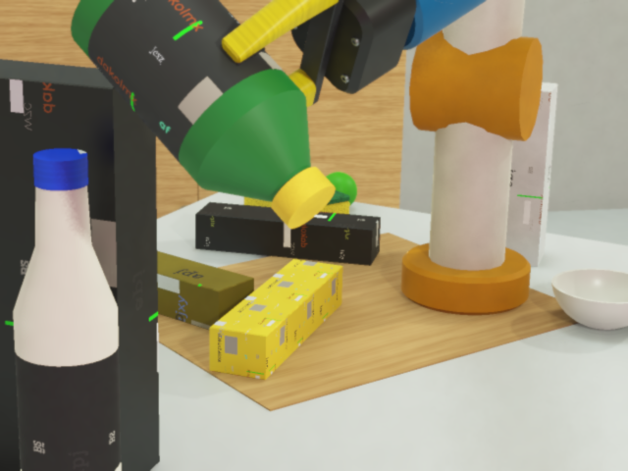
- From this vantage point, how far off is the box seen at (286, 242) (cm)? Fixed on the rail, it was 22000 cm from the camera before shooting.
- That 22000 cm doesn't fit this picture. I'd estimate 130.3 cm.
